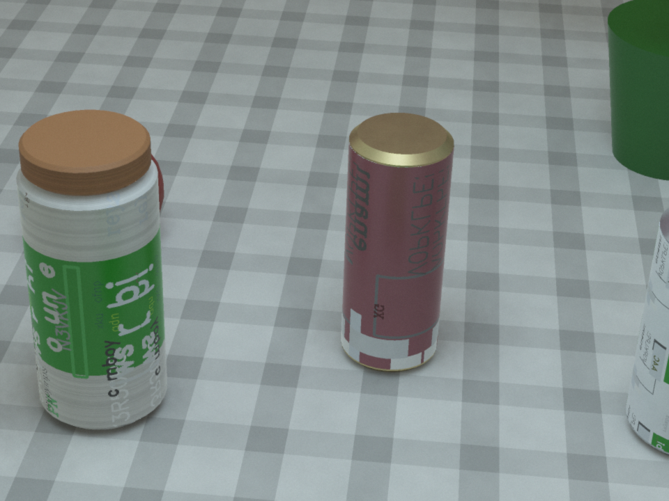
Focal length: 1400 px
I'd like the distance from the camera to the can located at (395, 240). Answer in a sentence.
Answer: Along the camera's viewing axis, the can located at (395, 240) is 703 mm out.
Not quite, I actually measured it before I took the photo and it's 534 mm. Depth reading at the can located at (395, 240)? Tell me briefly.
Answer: The depth of the can located at (395, 240) is 534 mm.
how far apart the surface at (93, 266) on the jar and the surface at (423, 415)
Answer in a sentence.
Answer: Taking depth into account, the surface at (93, 266) on the jar and the surface at (423, 415) are 146 mm apart.
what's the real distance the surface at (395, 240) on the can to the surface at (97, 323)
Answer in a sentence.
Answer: The distance from the surface at (395, 240) on the can to the surface at (97, 323) is 117 mm.
